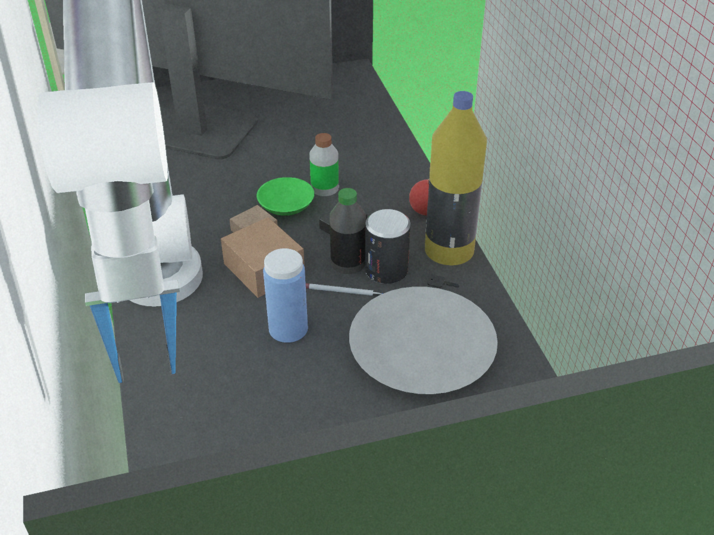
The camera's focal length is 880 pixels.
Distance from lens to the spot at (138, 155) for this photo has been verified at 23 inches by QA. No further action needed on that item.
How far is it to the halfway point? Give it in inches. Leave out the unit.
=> 11.5
